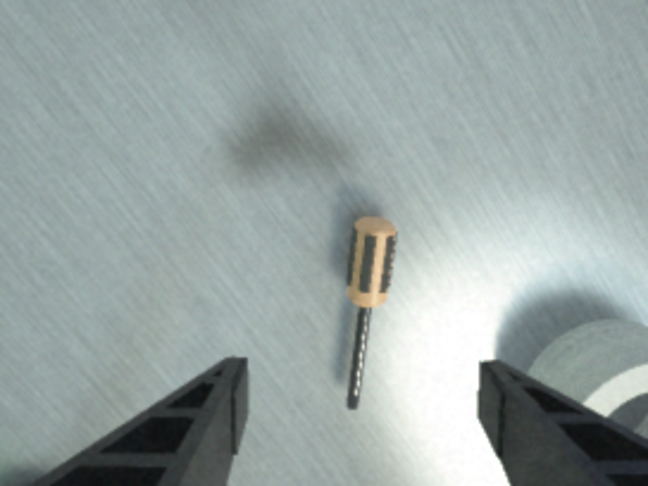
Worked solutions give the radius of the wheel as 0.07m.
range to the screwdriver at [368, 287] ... 0.287m
